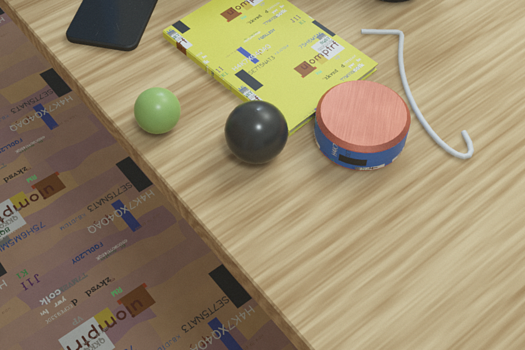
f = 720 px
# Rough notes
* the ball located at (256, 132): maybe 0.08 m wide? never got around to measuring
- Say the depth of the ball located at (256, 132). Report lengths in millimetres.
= 609
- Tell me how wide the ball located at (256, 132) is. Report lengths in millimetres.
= 55
